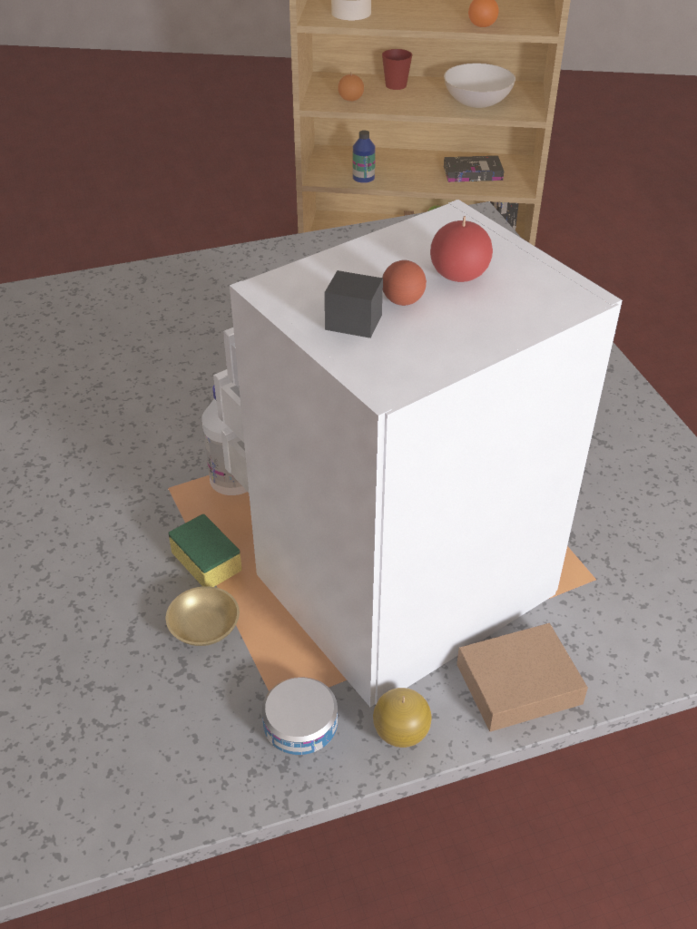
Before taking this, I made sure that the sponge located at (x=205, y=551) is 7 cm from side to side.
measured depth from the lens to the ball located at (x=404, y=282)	102 cm
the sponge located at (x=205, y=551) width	7 cm
